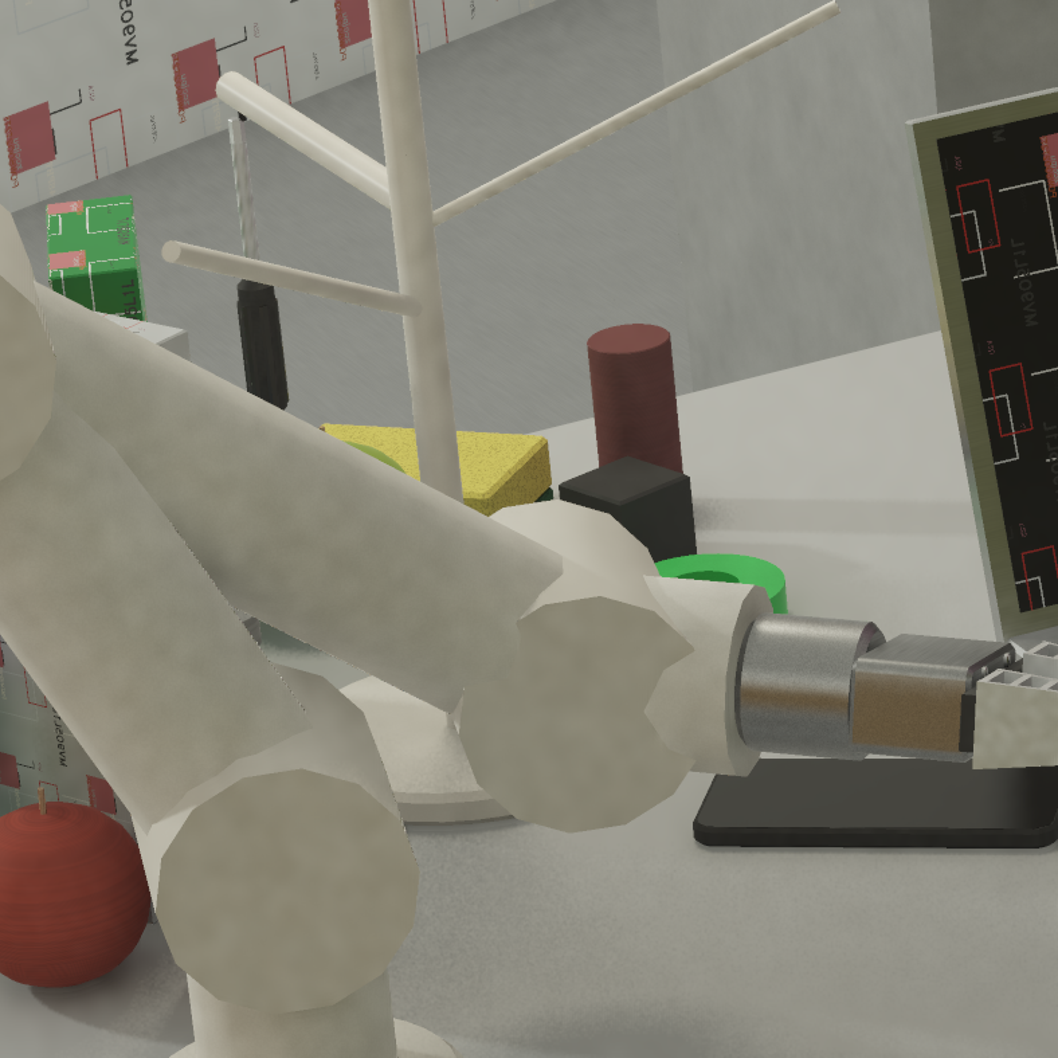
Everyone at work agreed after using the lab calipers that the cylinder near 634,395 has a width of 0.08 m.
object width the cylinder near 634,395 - 0.08 m
